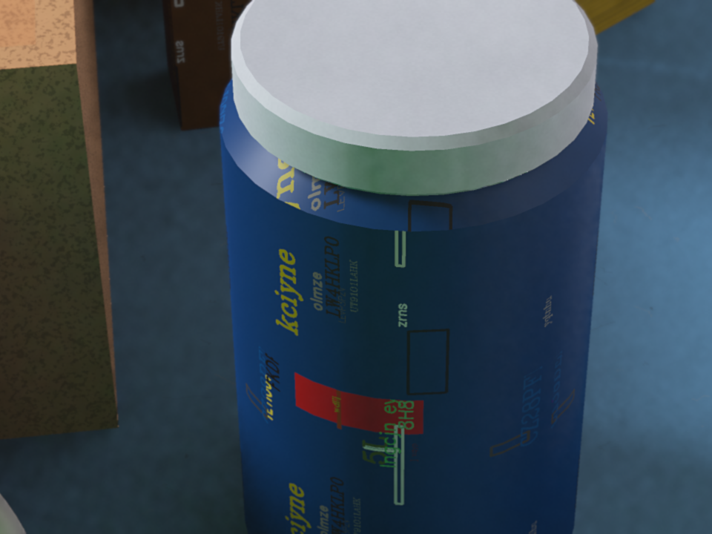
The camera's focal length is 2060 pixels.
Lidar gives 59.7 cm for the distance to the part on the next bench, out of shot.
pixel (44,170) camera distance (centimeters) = 50.8
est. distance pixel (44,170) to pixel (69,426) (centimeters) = 8.7
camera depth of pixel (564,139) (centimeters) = 43
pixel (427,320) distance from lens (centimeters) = 43.8
